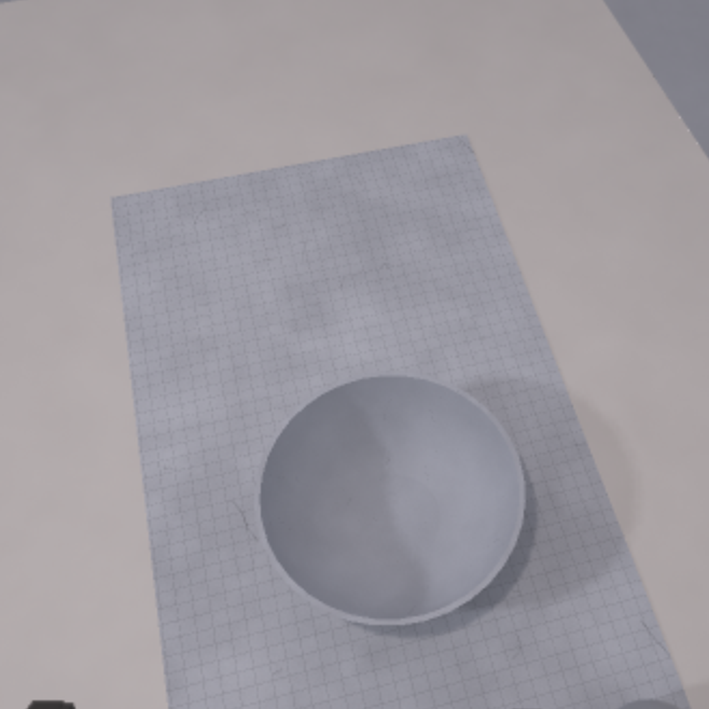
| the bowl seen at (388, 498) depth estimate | 16.3in |
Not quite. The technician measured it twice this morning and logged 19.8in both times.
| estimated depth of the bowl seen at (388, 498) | 19.8in |
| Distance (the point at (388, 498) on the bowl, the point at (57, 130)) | 19in |
